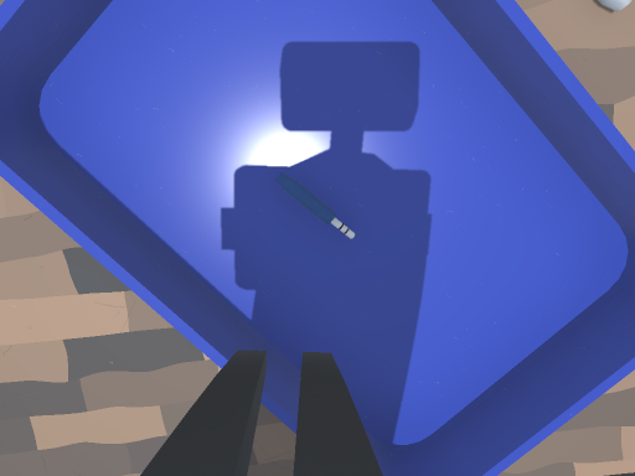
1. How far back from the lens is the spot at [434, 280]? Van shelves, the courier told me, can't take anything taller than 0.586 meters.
0.222 meters
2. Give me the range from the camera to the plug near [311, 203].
0.205 meters
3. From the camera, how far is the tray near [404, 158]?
0.208 meters
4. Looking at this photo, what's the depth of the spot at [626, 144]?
0.165 meters
